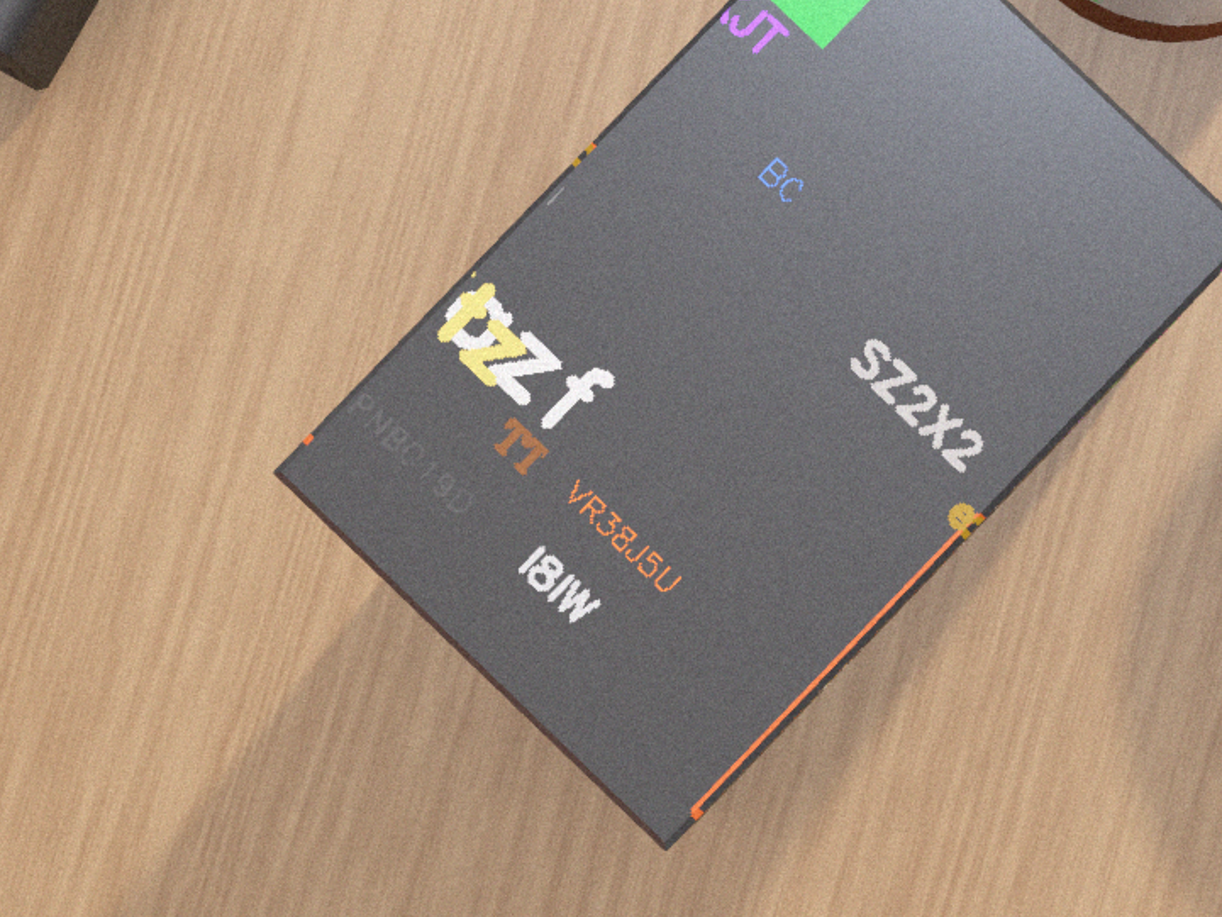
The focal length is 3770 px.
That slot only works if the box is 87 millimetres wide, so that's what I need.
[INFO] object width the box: 63 millimetres.
